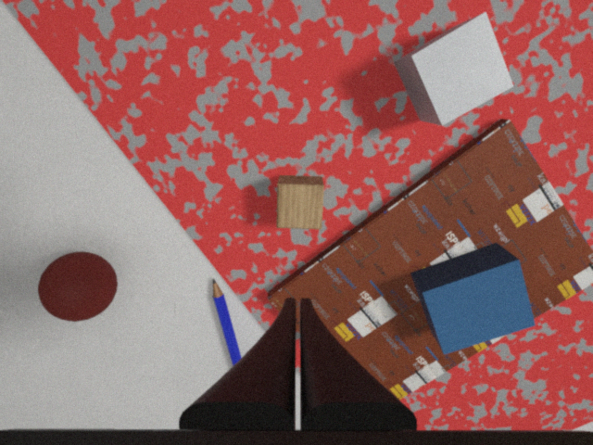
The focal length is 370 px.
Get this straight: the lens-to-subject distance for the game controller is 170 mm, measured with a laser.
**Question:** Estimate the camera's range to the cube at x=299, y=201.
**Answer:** 208 mm

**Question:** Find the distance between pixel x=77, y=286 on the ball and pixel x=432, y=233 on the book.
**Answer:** 211 mm

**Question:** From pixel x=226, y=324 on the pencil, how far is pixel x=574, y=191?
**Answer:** 238 mm

